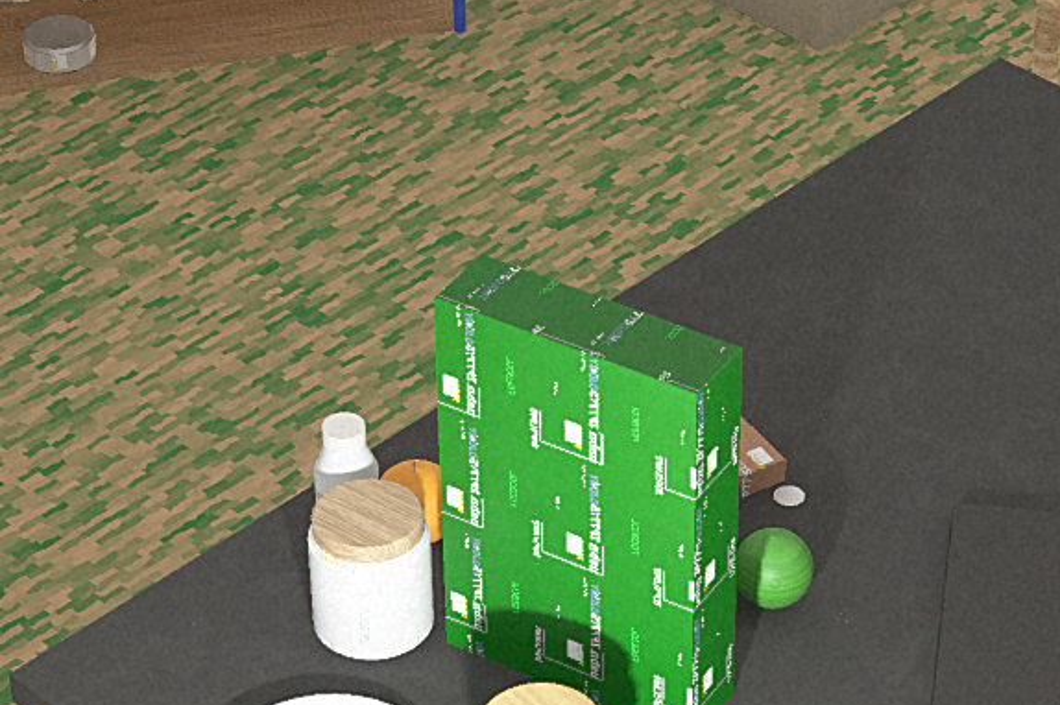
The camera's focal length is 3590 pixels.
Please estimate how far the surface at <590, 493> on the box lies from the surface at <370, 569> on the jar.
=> 18 cm
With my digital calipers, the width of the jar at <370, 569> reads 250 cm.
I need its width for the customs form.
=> I think there's been a mix-up: it looks like 8 cm, not 250 cm.
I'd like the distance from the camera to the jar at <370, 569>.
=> 244 cm
